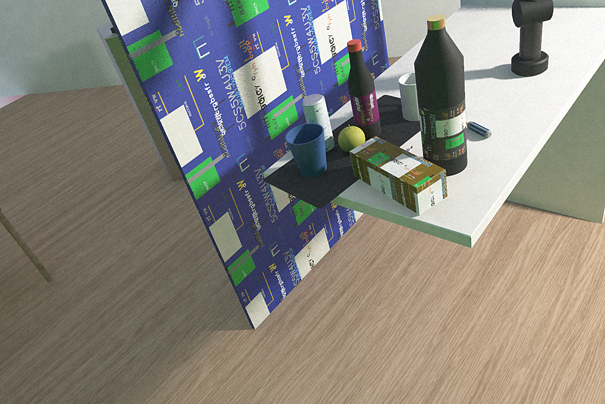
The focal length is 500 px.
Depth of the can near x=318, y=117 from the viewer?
113.3 centimeters, roughly.
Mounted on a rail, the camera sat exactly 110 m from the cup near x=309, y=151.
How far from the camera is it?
About 107.5 centimeters, going by the photo. Is 110 m a typo?
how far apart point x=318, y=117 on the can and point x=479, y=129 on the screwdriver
It's about 35.4 centimeters.
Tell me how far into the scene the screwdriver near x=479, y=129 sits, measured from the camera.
109.7 centimeters, roughly.
